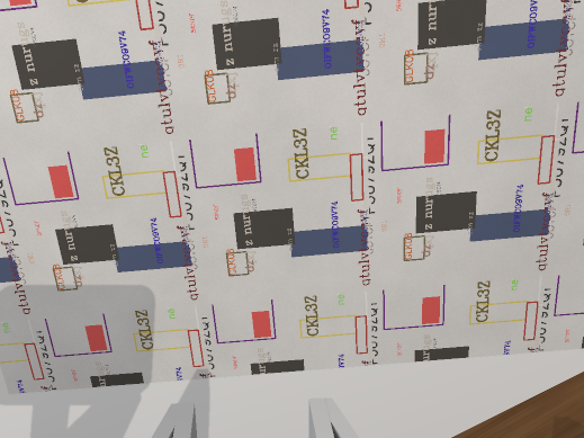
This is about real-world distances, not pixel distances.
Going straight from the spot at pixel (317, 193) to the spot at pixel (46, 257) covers 4.5in.
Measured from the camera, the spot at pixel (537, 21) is 8.2in away.
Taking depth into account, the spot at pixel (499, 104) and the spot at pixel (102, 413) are 8.5in apart.
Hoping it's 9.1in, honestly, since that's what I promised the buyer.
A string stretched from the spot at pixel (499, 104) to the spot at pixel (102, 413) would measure 8.5in.
